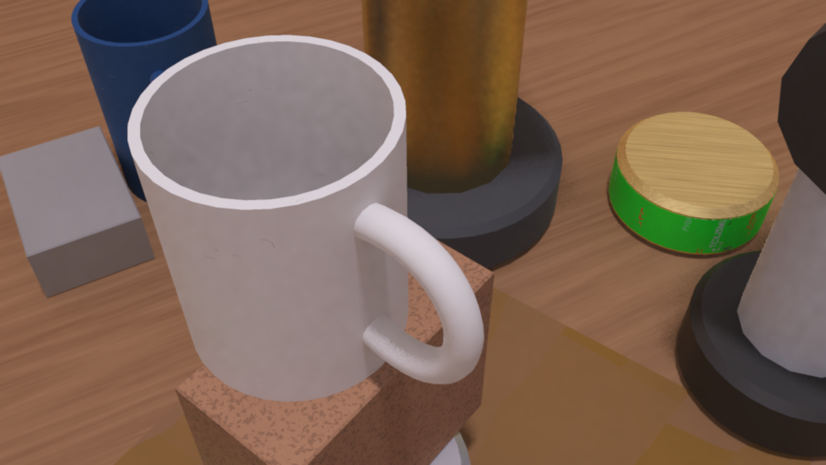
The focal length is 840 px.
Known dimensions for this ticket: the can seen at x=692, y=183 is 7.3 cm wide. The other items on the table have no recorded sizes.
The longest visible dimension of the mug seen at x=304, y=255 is 9.4 cm.
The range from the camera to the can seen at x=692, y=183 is 39.1 cm.
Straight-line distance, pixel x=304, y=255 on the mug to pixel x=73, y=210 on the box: 24.1 cm.
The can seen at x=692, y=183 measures 7.3 cm across.
